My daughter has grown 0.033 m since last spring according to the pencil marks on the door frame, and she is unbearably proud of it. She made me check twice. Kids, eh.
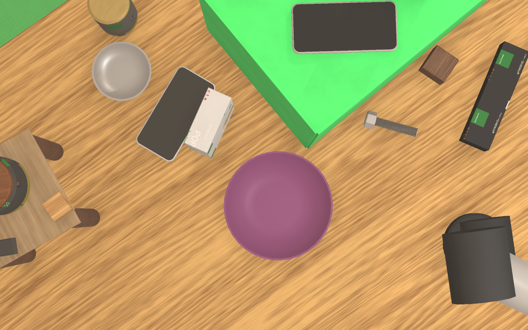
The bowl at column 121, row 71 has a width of 0.1 m.
